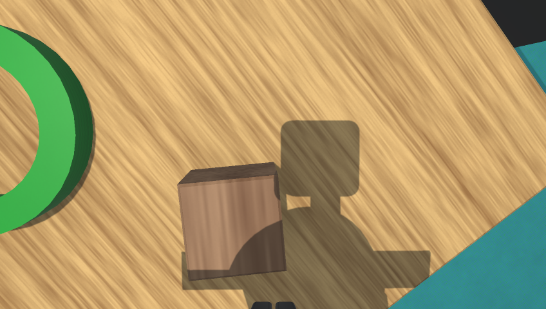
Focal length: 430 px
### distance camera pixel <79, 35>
233 mm.

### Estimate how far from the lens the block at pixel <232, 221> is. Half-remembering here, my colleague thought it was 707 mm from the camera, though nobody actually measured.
201 mm.

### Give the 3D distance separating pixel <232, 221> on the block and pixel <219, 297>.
77 mm.

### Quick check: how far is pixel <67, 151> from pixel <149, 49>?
70 mm.

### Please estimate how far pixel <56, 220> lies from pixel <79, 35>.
106 mm.

